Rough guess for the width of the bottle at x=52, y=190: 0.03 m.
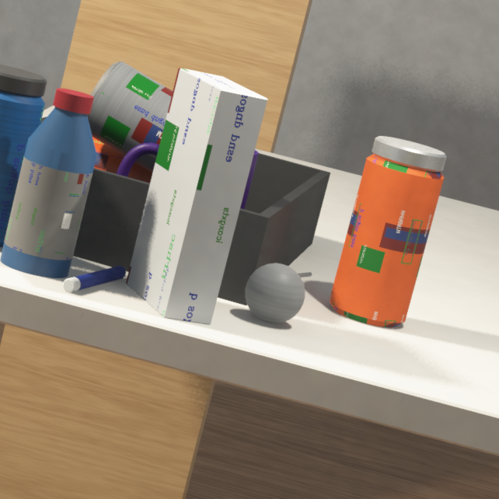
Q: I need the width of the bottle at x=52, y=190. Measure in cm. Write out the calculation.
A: Distance from the camera: about 148.2 cm
Endpoints: (19, 174), (88, 191)
Span in pixels = sqrt((88 - 19)^2 + (191 - 174)^2) = 71 px
Focal length: about 1910 px
Physical span = distance from the camera * span in pixels / focal length = 148.2 * 71 / 1910 = 5.5 cm
